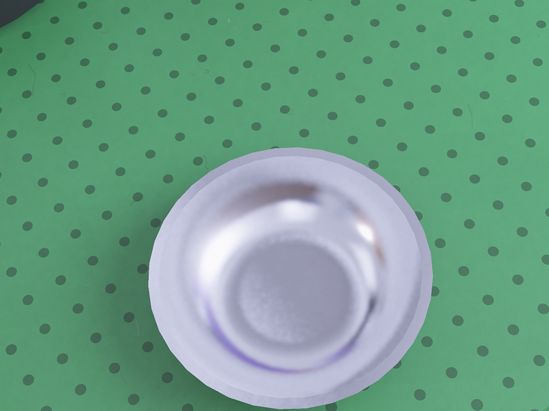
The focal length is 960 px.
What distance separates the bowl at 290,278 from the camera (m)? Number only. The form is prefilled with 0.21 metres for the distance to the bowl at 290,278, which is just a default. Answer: 0.288
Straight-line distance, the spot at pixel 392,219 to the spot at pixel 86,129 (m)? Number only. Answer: 0.11
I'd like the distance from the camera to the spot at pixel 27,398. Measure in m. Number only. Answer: 0.279
